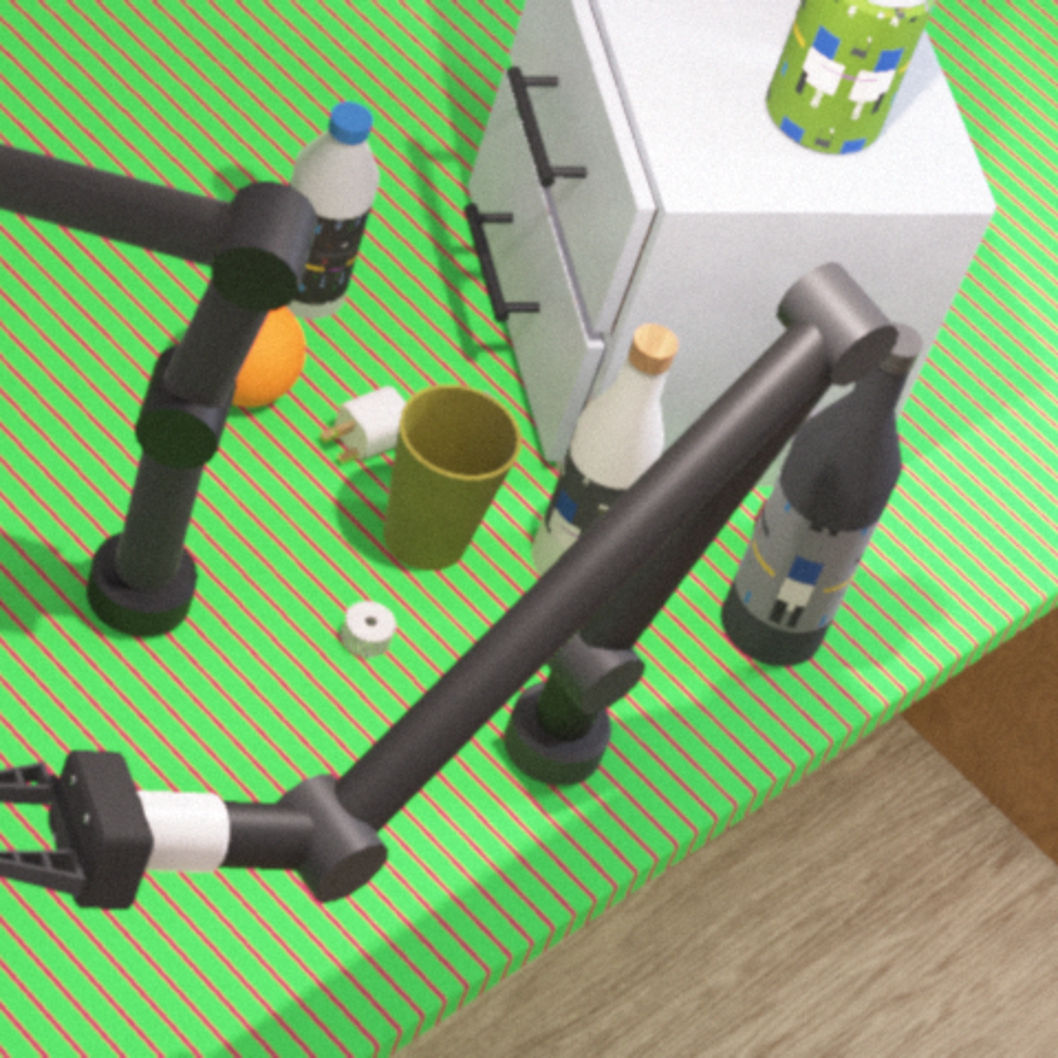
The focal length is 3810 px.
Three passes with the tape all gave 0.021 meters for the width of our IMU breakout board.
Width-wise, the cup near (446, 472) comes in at 0.07 meters.
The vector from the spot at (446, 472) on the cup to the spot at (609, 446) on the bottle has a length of 0.11 meters.
